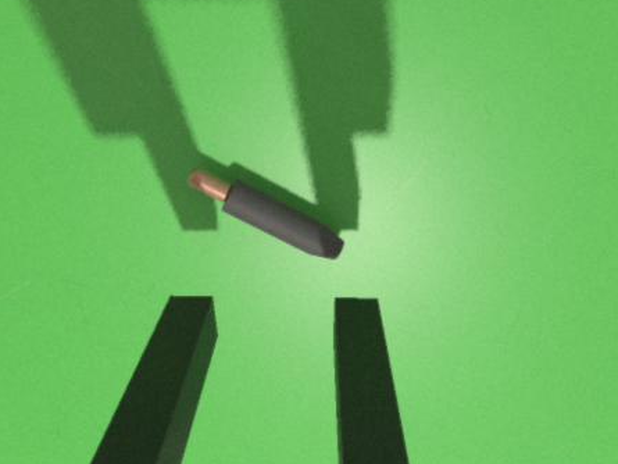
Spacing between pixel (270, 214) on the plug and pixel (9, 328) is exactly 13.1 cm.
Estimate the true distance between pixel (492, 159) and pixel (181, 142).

About 10.5 cm

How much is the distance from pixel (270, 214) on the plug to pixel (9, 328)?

13.1 cm

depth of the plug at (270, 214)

About 15.4 cm

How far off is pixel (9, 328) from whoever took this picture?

About 19.5 cm

